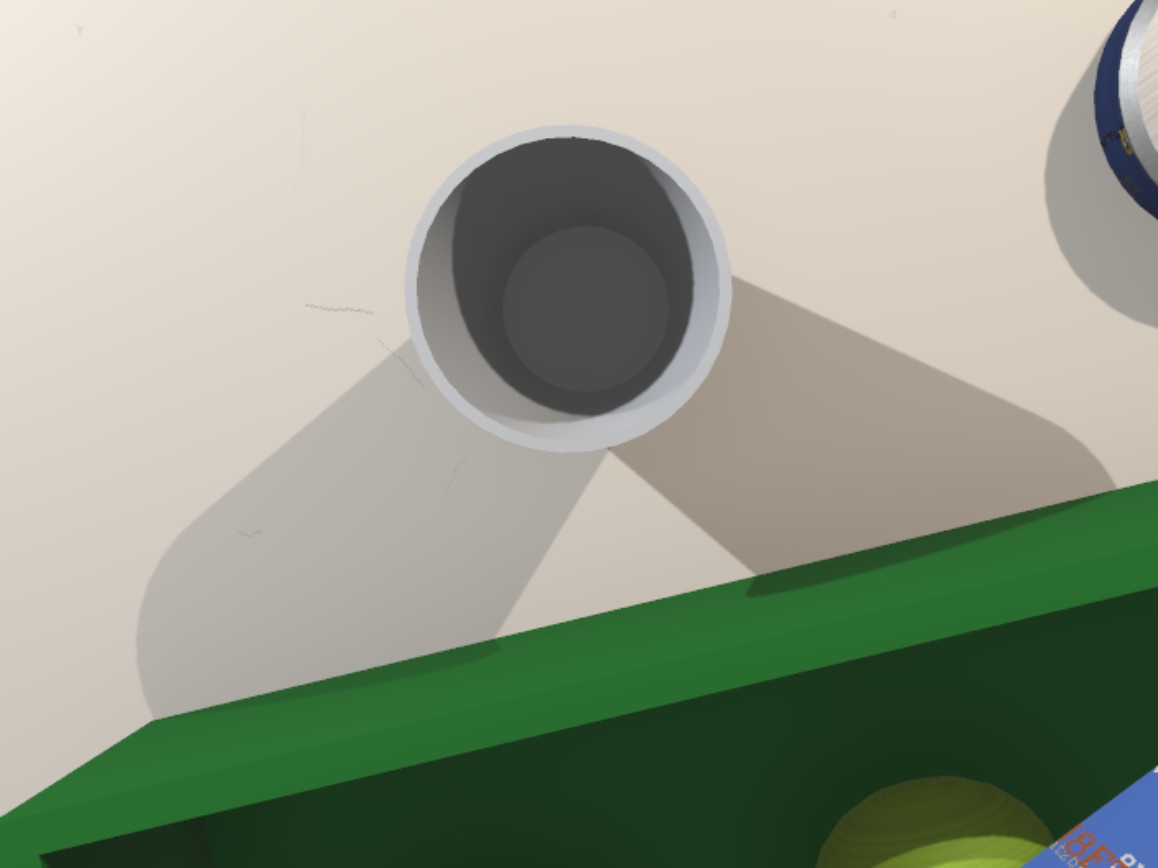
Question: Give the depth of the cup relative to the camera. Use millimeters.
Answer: 491

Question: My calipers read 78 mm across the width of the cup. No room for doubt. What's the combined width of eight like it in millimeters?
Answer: 624

